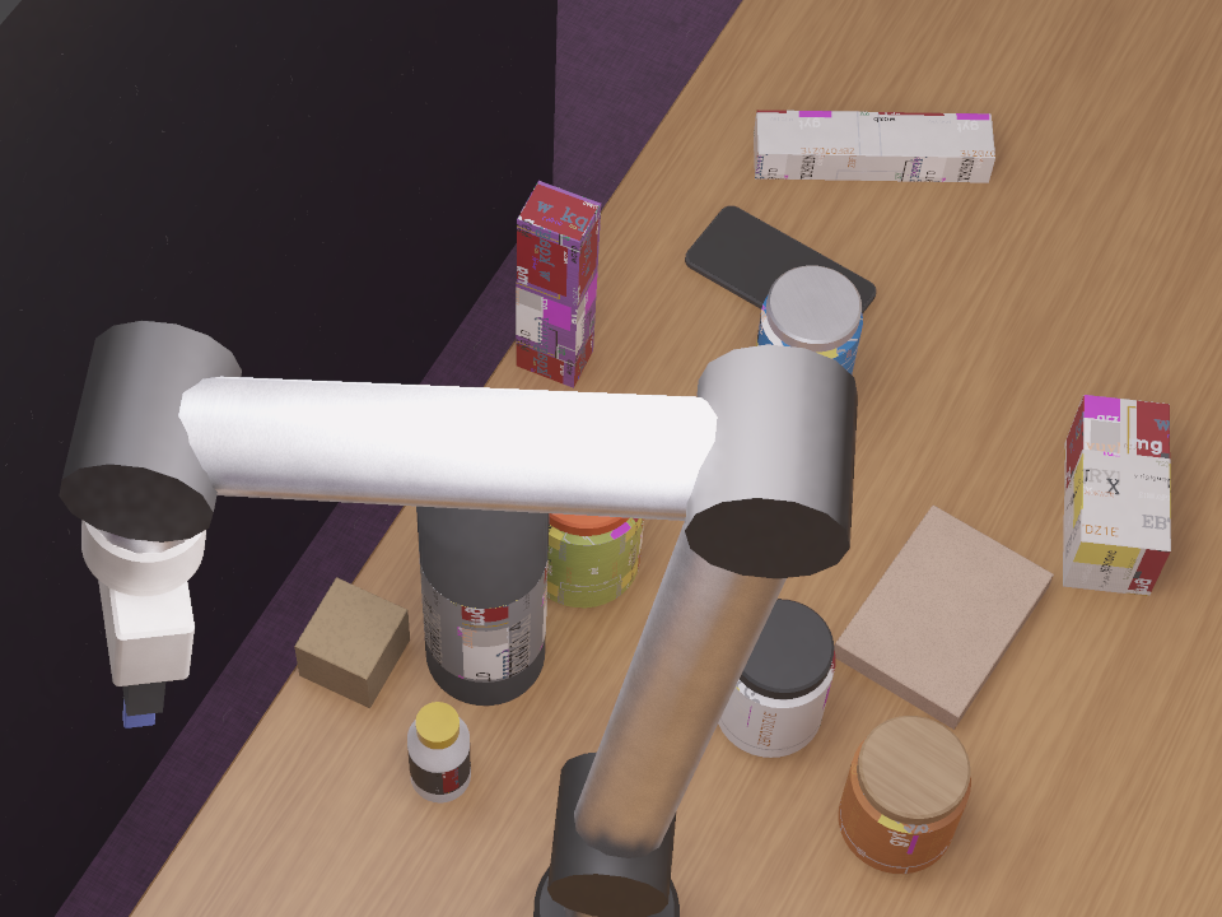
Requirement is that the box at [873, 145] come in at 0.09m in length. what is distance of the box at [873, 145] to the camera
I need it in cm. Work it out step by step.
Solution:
Real span ≈ 19.4 cm
Edge pixels: (753, 144), (993, 148)
Span in pixels = √((993 − 753)² + (148 − 144)²) = 240 px
Focal length ≈ 2490 px
Distance = focal length × real span ÷ span in pixels = 2490 × 19.4 ÷ 240 = 201.3 cm
